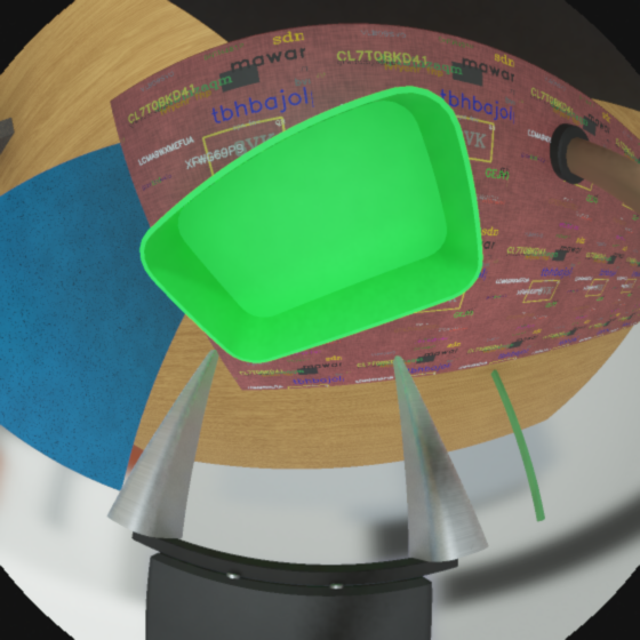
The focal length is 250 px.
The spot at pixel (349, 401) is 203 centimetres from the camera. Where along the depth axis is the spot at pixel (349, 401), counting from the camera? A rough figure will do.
203 centimetres

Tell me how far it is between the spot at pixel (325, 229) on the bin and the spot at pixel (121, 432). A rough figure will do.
63 centimetres

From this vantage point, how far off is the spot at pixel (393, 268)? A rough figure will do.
32 centimetres

